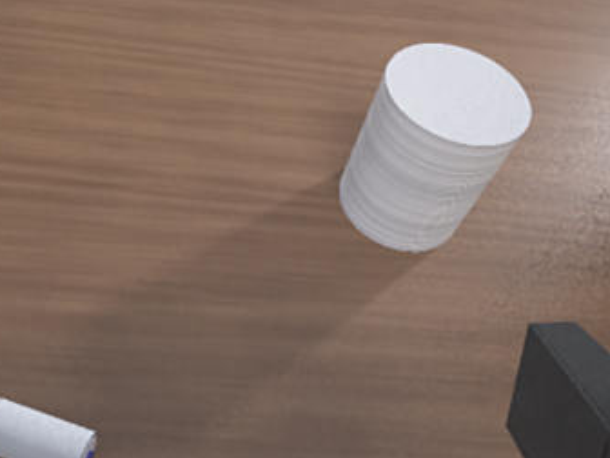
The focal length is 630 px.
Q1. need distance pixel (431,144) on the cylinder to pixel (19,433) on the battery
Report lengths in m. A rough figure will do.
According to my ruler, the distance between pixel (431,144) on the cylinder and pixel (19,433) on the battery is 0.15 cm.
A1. About 0.15 m, going by the photo. Is 0.15 cm a typo?

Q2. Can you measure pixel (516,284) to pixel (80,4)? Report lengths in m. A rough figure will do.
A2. 0.23 m

